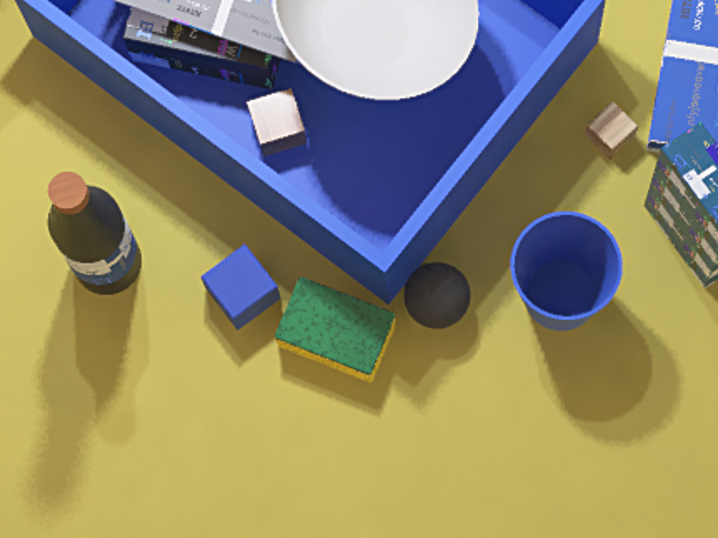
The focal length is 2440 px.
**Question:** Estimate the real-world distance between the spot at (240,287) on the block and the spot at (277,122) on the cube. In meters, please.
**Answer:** about 0.15 meters

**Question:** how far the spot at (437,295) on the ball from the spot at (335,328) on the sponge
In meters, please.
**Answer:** about 0.09 meters

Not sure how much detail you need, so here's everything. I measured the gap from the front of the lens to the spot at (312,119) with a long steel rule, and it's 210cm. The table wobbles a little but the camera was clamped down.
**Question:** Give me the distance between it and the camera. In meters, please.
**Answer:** 2.1 meters

